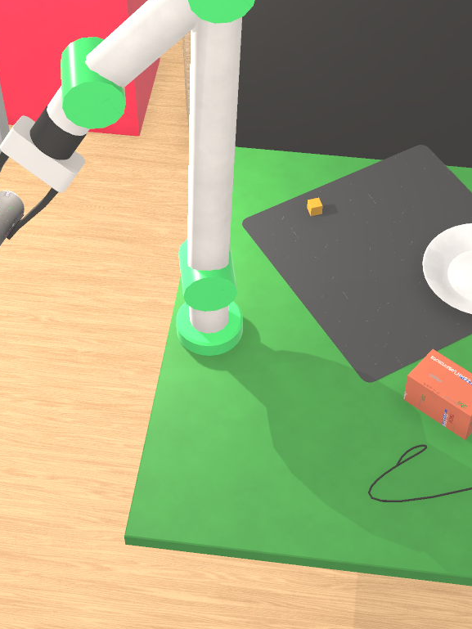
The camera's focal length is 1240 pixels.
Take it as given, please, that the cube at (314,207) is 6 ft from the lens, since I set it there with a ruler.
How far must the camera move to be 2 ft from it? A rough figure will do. That would be 4 ft.
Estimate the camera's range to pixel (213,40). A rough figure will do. That's 4 ft.
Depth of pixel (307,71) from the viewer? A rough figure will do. 7 ft.
